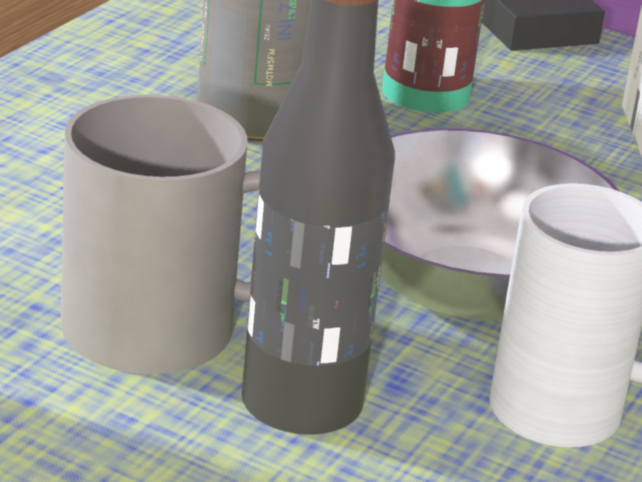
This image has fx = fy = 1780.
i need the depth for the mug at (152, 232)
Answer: Approx. 83.3 cm.
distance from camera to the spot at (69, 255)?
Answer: Approx. 86.6 cm.
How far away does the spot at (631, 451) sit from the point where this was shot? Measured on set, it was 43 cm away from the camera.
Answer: 43 cm.
